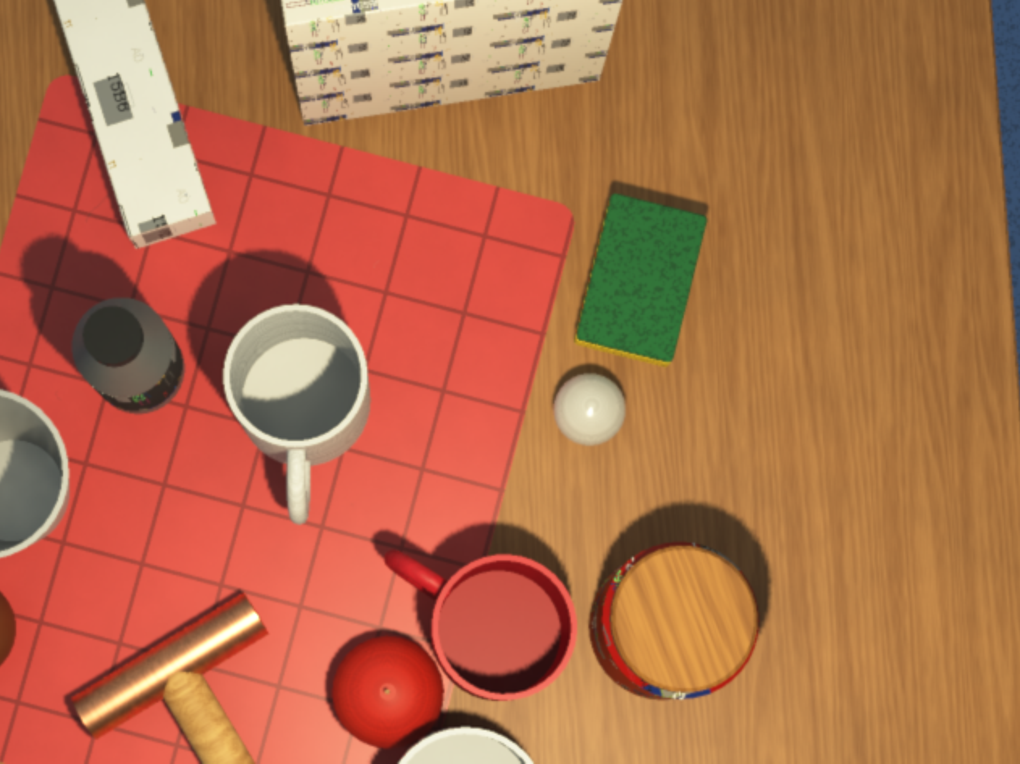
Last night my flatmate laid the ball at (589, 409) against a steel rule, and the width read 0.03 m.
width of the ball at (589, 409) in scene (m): 0.03
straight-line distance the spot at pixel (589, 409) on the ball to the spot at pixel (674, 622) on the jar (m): 0.12
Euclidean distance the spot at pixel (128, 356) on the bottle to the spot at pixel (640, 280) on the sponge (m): 0.23
